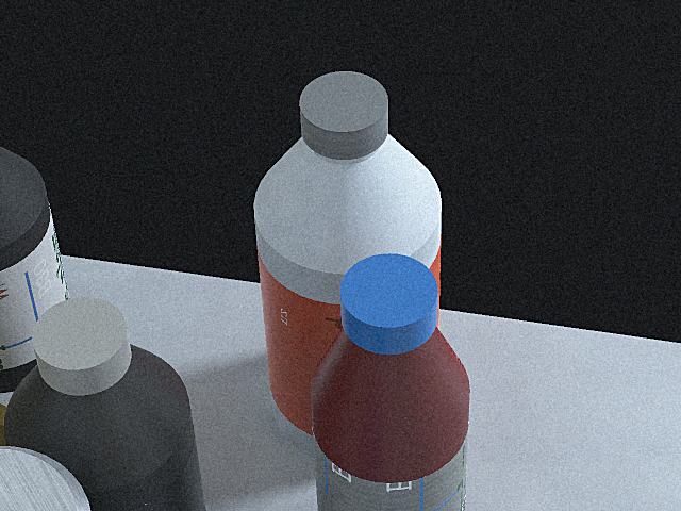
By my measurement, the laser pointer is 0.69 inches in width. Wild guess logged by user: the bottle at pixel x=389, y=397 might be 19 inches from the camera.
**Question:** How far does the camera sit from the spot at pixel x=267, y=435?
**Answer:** 27.7 inches

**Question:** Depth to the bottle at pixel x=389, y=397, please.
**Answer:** 21.6 inches

